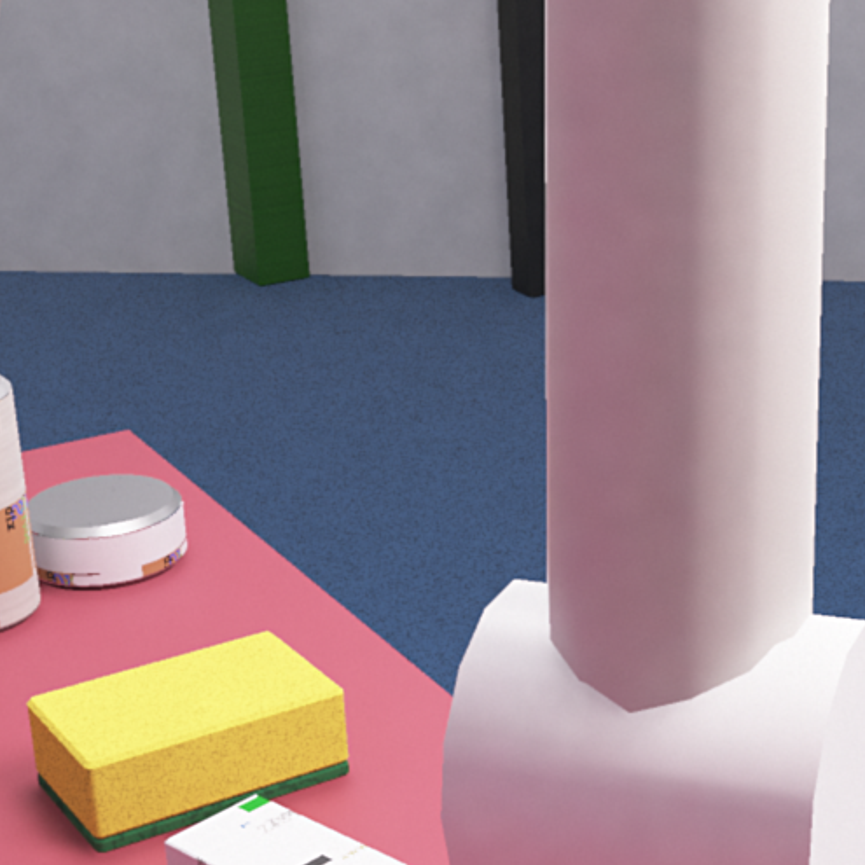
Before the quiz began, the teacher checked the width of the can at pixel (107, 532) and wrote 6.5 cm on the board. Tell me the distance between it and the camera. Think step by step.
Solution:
Physical size ≈ 6.5 cm (given)
Edge pixels: (34, 541), (183, 521)
Size in pixels = √((183 - 34)² + (541 - 521)²) = 150 px
Focal length ≈ 2160 px
Distance from the camera = focal length × physical size / size in pixels = 2160 × 6.5 / 150 = 93.6 cm
